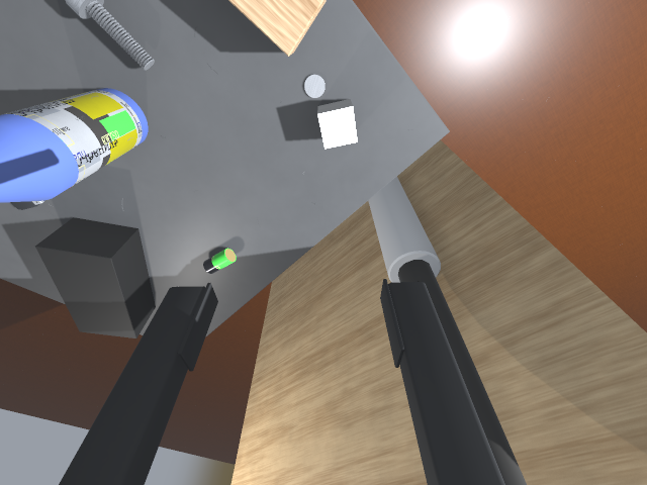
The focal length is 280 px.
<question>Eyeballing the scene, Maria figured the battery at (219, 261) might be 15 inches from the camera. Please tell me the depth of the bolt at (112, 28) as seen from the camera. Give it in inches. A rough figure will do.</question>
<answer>The camera is 11 inches from the bolt at (112, 28).</answer>
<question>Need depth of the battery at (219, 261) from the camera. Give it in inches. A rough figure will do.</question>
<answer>That's 18 inches.</answer>
